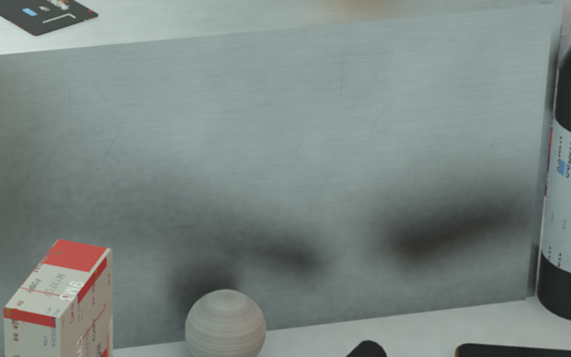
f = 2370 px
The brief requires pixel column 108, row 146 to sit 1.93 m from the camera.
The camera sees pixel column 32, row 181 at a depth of 1.59 m.
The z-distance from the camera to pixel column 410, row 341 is 1.7 m.
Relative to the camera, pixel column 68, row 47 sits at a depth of 1.55 m.
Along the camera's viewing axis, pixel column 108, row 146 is 1.6 m out.
